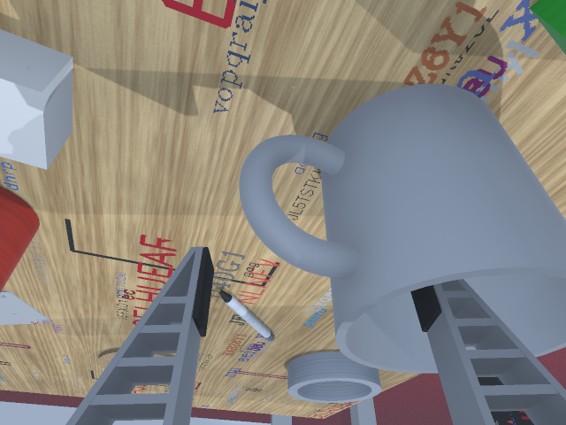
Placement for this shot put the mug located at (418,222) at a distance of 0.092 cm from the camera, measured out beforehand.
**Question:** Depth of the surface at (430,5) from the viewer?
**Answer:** 0.11 metres

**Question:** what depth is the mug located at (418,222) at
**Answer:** It looks closer to 0.092 metres, so I'd double-check that 0.092 cm.

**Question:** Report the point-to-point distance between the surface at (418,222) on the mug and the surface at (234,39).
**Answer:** 0.084 metres

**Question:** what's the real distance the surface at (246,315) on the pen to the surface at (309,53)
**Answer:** 0.199 metres

